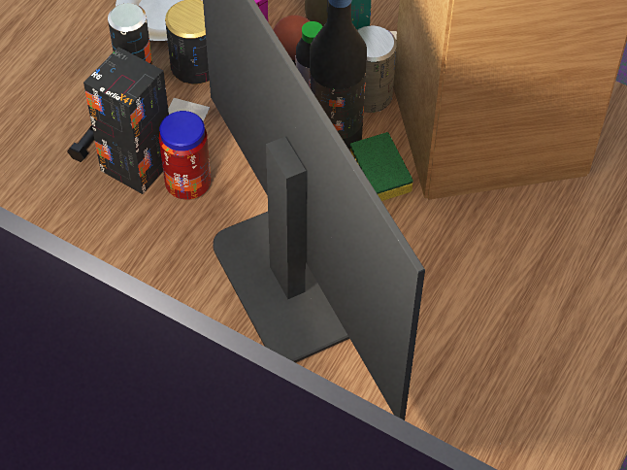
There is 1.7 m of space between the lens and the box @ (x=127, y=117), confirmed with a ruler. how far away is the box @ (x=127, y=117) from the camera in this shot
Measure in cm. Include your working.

Distance from the camera ≈ 170.0 cm (from the question)
No estimate is needed, so the answer is 170.0 cm.
